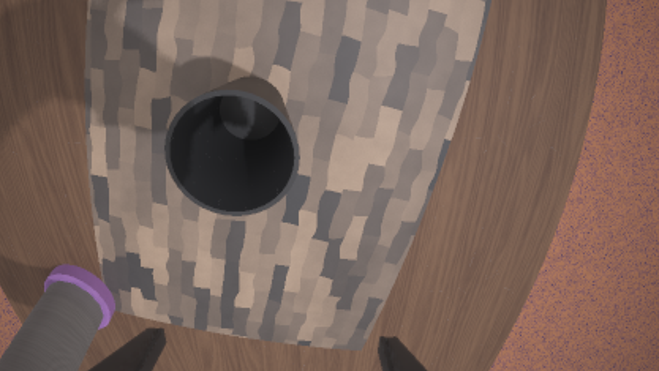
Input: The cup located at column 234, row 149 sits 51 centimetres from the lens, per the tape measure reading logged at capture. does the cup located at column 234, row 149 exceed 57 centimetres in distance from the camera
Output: no
